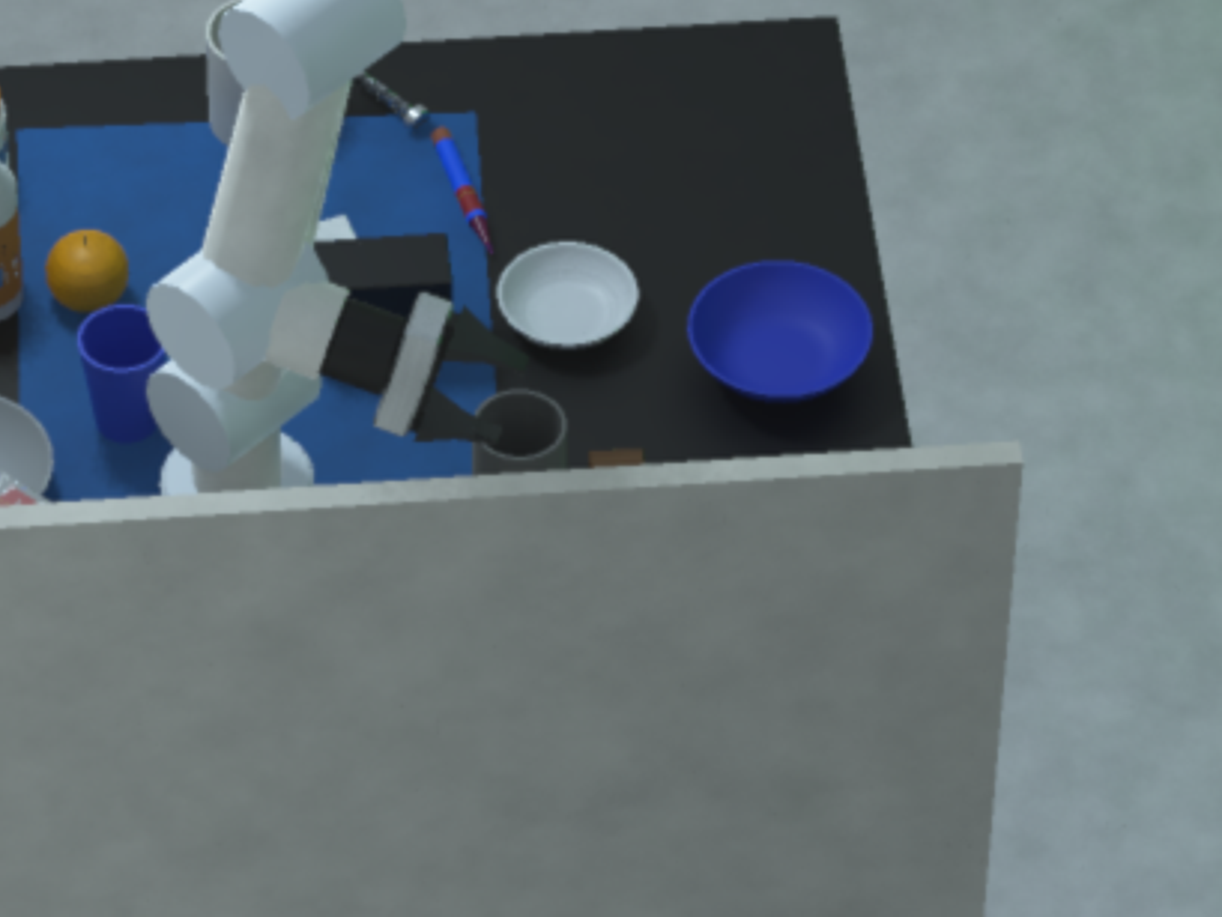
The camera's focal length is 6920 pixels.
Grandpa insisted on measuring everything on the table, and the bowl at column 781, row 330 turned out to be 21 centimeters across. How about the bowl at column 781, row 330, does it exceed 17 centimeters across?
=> yes
